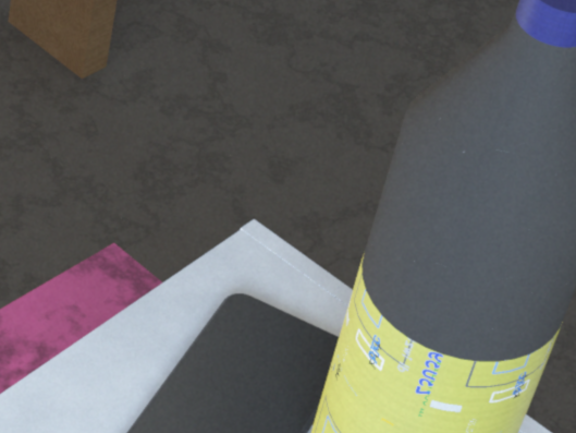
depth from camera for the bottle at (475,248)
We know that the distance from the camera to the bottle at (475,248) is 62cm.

62cm.

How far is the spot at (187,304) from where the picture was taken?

82.3cm.

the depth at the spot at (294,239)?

234.5cm.

